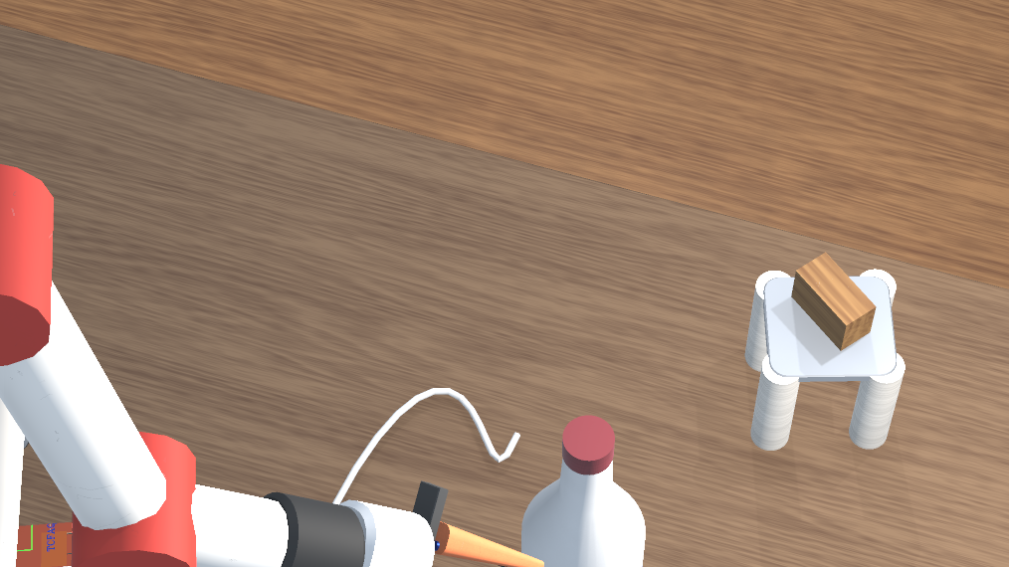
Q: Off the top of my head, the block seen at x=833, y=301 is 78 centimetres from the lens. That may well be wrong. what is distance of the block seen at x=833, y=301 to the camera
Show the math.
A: Physical span ≈ 6.3 cm
Endpoints: (802, 267), (864, 335)
Span in the image = √((864 − 802)² + (335 − 267)²) = 92 px
Focal length ≈ 2460 px
Depth = focal length × physical span ÷ span in the image = 2460 × 6.3 ÷ 92 = 168.5 cm
